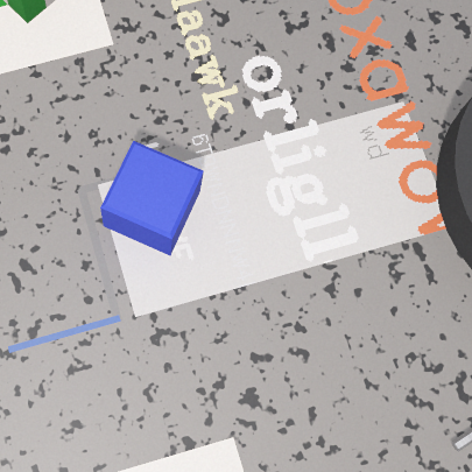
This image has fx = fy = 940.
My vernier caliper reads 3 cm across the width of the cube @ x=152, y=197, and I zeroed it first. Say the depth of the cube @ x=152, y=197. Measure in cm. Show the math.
Physical size ≈ 3.0 cm (as stated)
Opposite edges: (113, 180), (189, 214)
Size in pixels = √((189 − 113)² + (214 − 180)²) = 83 px
Distance from the camera = focal length × physical size / size in pixels = 940 × 3.0 / 83 = 34.0 cm
